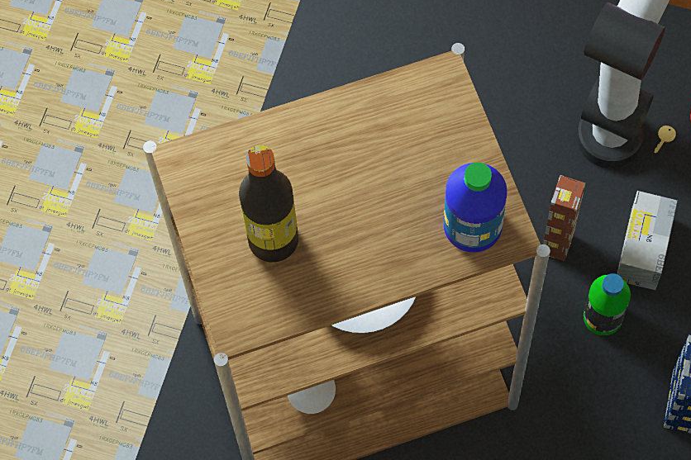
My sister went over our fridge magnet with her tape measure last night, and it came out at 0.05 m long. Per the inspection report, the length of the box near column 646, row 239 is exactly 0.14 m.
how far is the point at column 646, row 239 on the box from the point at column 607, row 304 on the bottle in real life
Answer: roughly 0.14 m
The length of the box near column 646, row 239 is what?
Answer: 0.14 m
